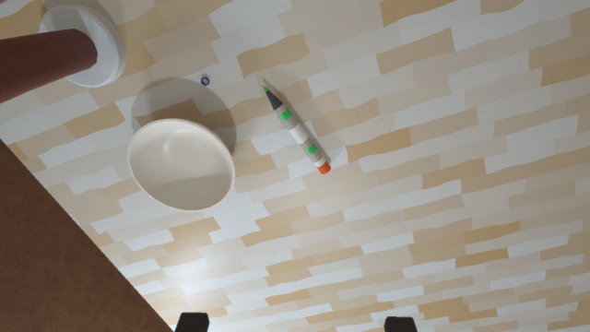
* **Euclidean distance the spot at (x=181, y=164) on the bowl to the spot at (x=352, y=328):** 18.9 inches.
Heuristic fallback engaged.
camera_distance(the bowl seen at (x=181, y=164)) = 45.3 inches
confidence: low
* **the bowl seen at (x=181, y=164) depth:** 17.1 inches.
